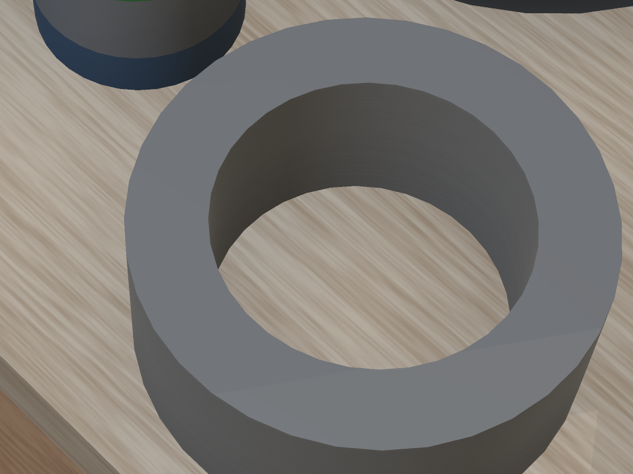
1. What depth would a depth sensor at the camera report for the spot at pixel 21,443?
Roughly 127.6 cm
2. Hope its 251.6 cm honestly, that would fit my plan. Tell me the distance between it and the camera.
Roughly 127.6 cm
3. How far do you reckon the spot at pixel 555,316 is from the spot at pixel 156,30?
Roughly 13.2 cm
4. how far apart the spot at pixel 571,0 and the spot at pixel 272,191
Roughly 9.6 cm
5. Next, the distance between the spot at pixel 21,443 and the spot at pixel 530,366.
Roughly 89.8 cm
